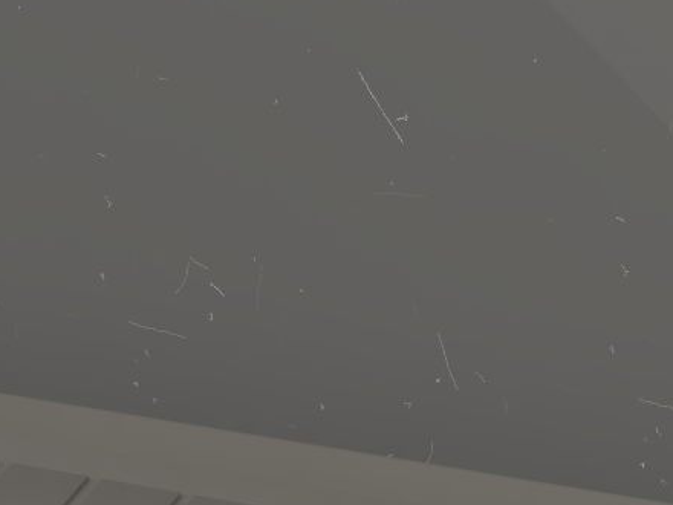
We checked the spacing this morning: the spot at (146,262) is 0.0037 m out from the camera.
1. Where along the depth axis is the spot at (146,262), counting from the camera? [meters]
It looks closer to 0.61 m, so I'd double-check that 0.0037 m.
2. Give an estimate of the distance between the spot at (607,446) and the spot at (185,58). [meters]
0.09 m
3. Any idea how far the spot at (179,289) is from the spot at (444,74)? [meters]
0.07 m
